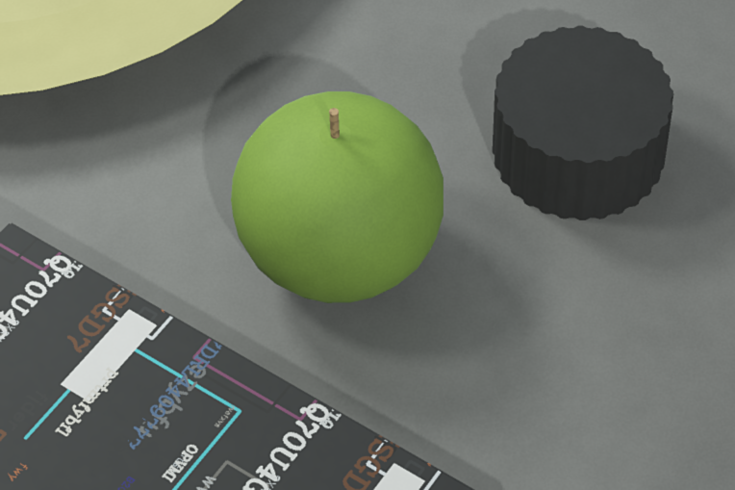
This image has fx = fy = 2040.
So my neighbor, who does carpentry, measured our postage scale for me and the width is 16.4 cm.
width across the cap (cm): 5.2
